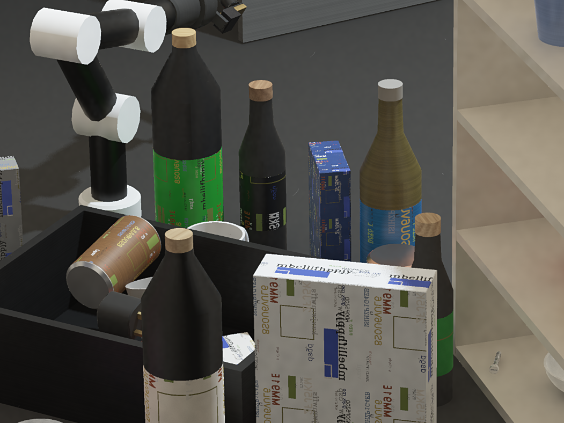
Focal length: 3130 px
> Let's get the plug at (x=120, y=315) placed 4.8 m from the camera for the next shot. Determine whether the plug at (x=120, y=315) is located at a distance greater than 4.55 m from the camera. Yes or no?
no
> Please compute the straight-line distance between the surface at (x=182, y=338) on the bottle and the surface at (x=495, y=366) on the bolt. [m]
about 0.48 m
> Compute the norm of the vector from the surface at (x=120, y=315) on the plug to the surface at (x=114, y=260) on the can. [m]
about 0.11 m
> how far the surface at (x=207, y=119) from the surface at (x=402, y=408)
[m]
about 0.7 m
